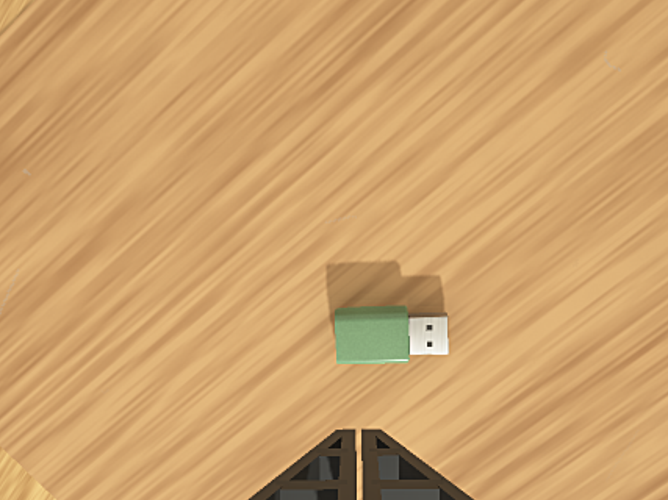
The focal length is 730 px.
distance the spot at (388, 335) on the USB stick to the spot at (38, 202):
11.4 cm
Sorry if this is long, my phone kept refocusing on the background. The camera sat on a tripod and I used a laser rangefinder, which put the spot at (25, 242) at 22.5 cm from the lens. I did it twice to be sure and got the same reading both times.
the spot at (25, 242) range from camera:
22.5 cm
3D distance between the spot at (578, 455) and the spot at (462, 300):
6.5 cm
